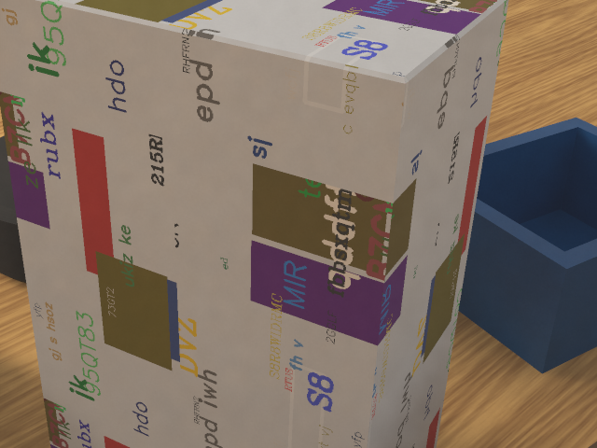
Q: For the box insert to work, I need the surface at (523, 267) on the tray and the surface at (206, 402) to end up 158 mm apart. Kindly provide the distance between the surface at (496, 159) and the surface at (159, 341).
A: about 207 mm
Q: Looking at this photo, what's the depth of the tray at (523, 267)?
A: about 317 mm
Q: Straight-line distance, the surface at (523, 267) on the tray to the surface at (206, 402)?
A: about 144 mm
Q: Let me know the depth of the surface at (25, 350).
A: about 324 mm
